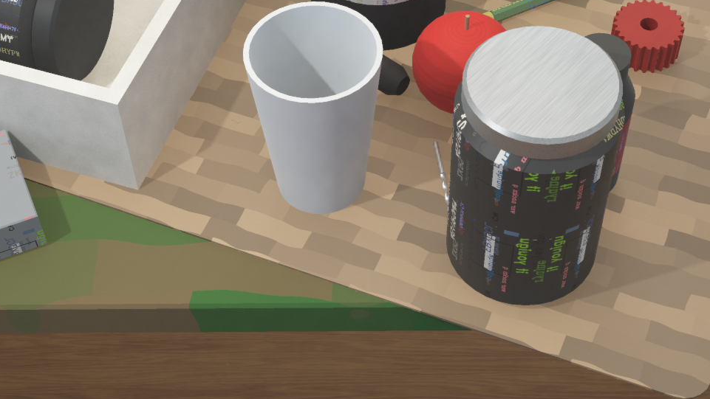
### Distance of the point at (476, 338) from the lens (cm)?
152 cm

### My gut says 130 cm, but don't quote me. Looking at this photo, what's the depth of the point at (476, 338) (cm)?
152 cm

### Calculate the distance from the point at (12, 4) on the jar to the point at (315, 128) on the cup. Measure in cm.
20 cm

